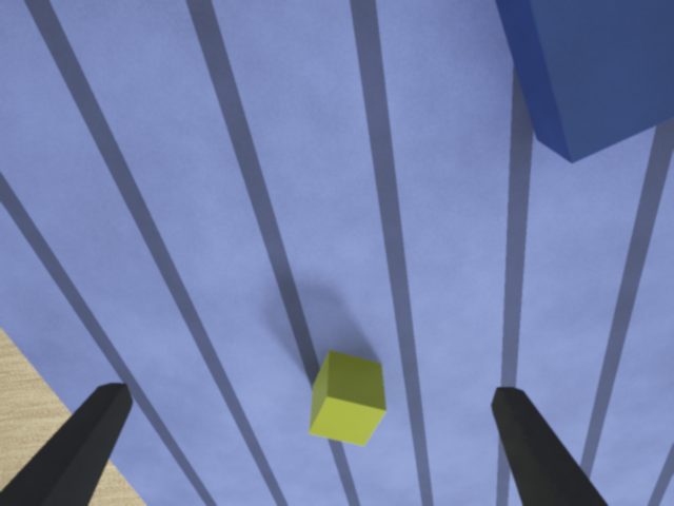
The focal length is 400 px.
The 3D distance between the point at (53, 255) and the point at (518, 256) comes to 6.9 in.
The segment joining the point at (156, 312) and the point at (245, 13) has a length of 4.6 in.
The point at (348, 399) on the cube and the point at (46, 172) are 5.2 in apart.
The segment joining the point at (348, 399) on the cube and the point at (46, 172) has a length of 5.2 in.
